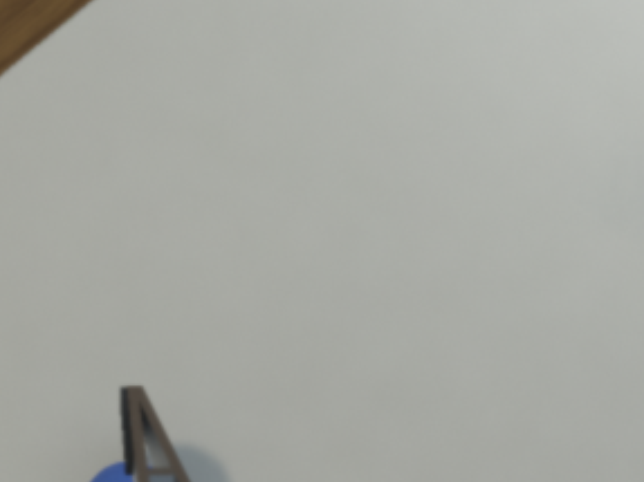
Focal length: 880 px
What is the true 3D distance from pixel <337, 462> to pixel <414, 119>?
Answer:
about 15.8 cm
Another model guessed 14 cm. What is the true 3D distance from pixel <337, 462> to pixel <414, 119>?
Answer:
about 15.8 cm
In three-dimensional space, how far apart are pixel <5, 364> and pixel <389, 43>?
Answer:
about 23.5 cm
